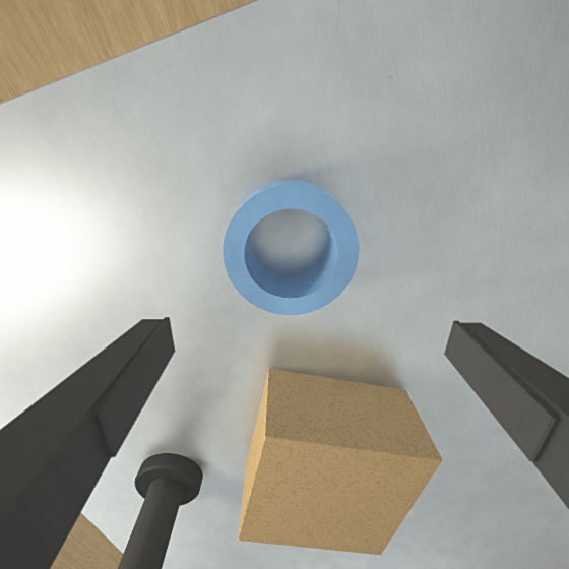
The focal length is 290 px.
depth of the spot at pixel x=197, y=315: 314 mm
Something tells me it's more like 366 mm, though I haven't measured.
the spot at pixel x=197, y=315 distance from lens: 314 mm
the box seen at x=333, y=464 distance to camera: 278 mm
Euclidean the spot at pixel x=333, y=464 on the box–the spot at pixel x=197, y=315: 200 mm
